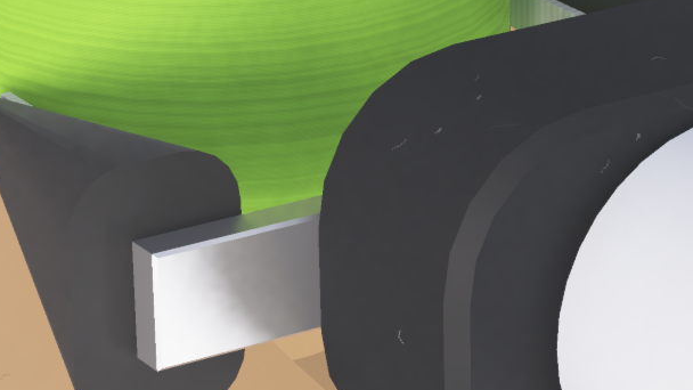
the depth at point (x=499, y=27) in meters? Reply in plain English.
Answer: Measured from the camera, point (x=499, y=27) is 0.545 meters away.
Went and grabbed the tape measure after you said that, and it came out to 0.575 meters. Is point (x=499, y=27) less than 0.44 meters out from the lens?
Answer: Nope.
